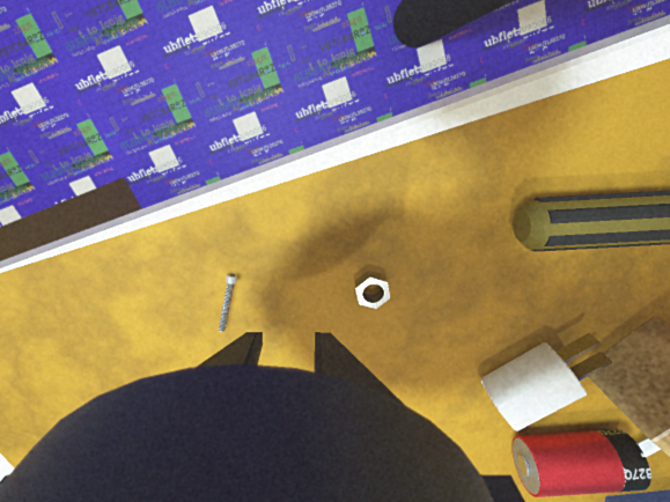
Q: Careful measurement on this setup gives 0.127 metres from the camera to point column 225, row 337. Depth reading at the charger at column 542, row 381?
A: 0.122 metres
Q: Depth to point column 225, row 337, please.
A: 0.127 metres
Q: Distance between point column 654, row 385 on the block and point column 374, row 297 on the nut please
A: 0.093 metres
